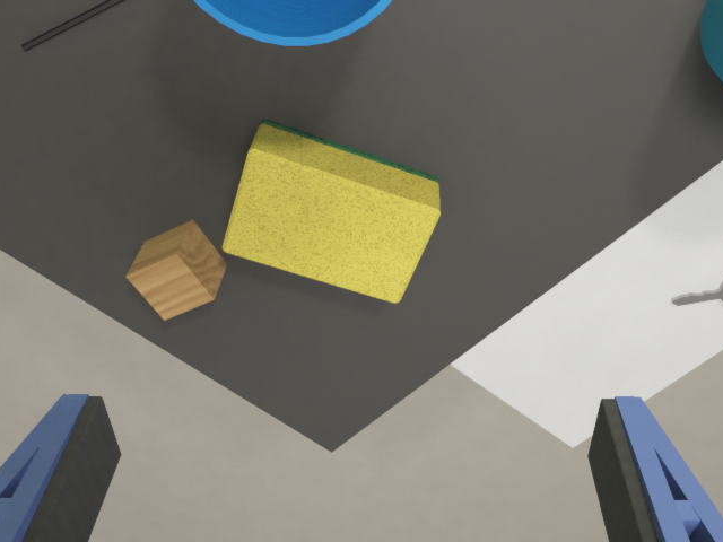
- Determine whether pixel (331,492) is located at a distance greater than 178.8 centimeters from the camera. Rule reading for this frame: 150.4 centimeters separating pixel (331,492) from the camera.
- No.
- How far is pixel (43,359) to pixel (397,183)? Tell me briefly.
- I get 119.3 centimeters.
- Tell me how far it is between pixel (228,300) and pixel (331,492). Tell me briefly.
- It comes to 121.7 centimeters.
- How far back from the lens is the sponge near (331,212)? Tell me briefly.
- 29.8 centimeters from the camera.
